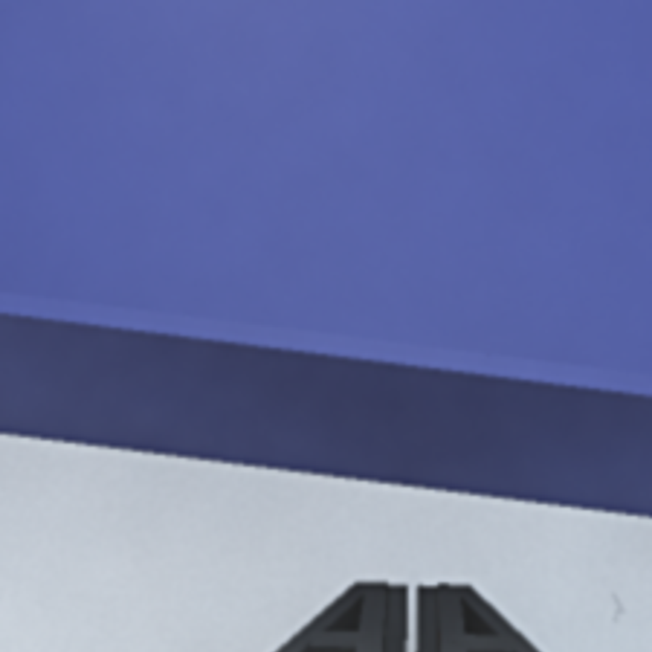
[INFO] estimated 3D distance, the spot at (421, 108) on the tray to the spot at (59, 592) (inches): 4
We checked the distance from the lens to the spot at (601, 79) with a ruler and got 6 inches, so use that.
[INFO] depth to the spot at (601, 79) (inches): 6
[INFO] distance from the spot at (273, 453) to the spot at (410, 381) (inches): 1
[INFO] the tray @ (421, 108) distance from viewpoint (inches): 6
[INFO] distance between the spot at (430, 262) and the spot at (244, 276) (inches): 1
